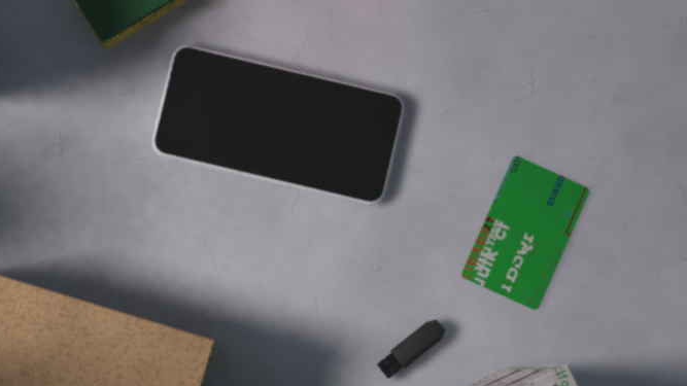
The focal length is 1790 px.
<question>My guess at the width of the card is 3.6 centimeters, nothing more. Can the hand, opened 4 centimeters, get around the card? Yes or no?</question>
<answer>no</answer>
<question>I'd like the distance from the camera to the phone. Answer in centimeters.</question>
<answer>113.6 centimeters</answer>
